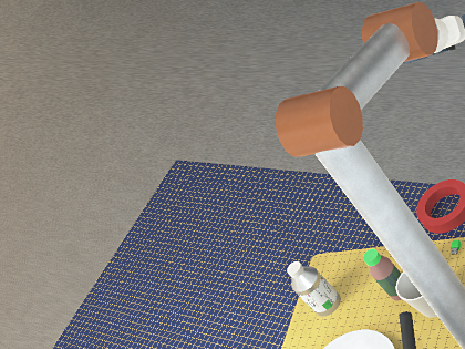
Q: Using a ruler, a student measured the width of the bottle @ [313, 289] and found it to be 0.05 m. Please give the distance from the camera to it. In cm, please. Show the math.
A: Real span = 5.0 cm (as stated)
Opposite edges: (302, 297), (322, 277)
Apparent span = sqrt((322 - 302)^2 + (297 - 277)^2) = 28 px
Focal length ≈ 1100 px
Distance from the camera = focal length * real span / apparent span = 1100 * 5.0 / 28 = 196.4 cm
